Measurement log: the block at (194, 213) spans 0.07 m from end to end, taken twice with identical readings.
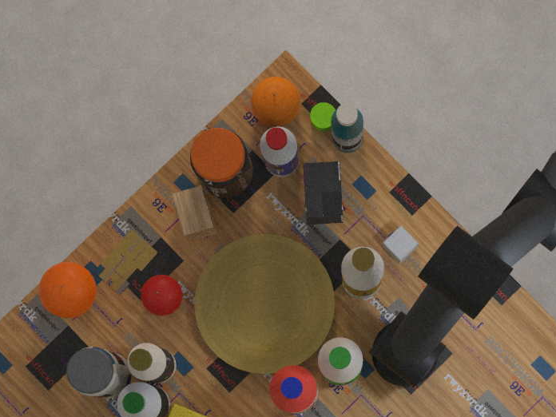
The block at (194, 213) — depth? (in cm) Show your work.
Actual size = 7.0 cm (from the question)
Opposite edges: (187, 190), (201, 237)
Size in the image = sqrt((201 - 187)^2 + (237 - 190)^2) = 49 px
Focal length ≈ 1240 px
Distance = focal length * actual size / size in the image = 1240 * 7.0 / 49 = 177.1 cm
